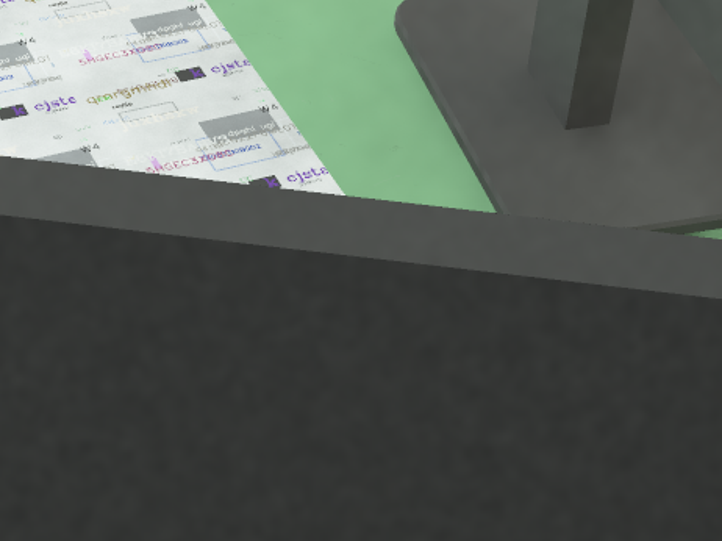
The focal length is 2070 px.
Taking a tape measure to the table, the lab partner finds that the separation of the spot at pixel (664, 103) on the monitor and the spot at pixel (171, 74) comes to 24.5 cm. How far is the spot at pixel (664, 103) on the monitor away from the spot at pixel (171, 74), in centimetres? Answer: I get 24.5 cm.
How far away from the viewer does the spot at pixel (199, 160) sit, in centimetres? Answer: The camera is 97.9 cm from the spot at pixel (199, 160).
